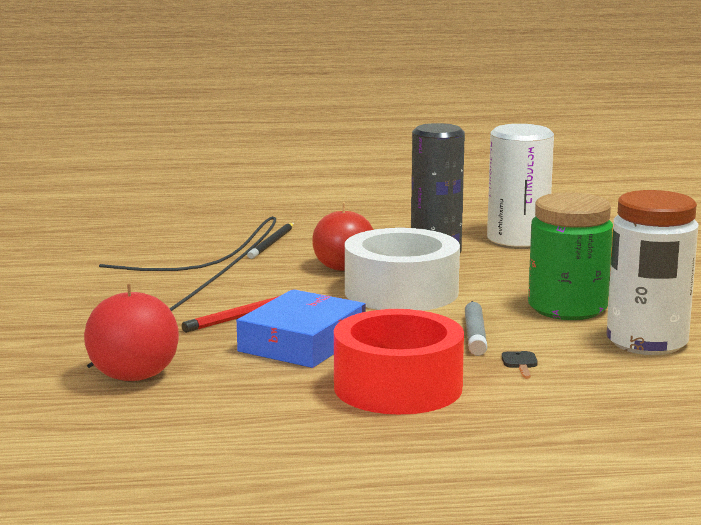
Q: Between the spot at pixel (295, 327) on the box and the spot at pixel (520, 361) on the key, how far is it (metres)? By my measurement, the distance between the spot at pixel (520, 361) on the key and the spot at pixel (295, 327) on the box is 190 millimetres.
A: 0.19 m.
